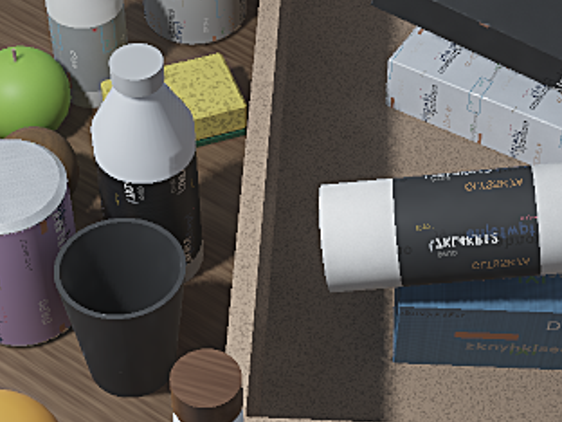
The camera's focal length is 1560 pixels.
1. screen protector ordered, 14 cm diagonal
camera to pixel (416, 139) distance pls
105.4 cm from the camera.
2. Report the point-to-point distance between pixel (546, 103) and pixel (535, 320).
Somewhere around 19.3 cm.
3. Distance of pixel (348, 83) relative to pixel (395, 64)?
Estimated: 5.6 cm.
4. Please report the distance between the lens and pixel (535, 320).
Roughly 87.7 cm.
